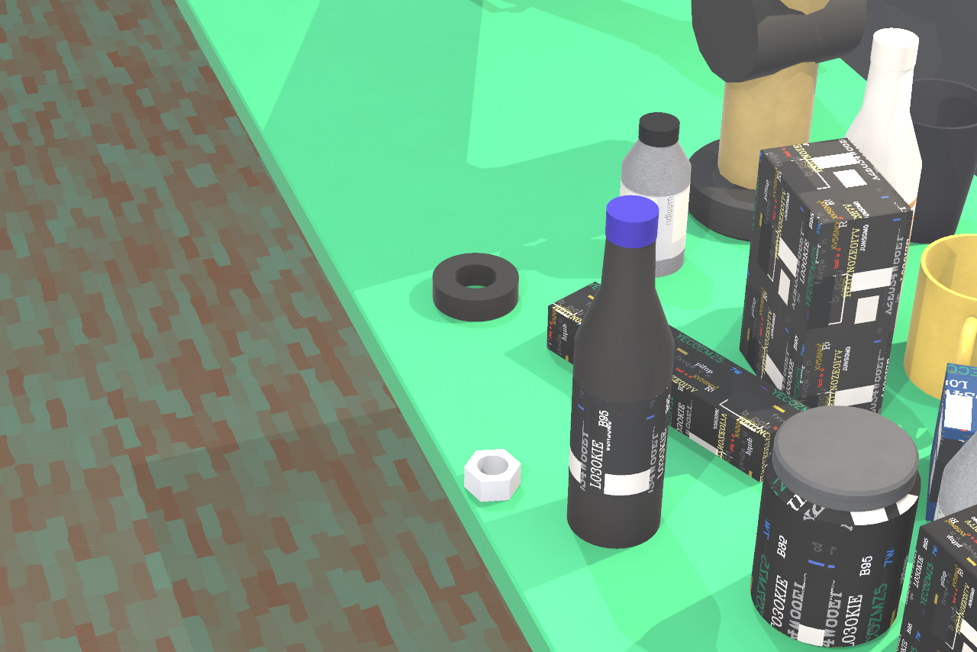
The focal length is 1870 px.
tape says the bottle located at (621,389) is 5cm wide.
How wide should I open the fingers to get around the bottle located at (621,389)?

5cm

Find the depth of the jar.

89cm

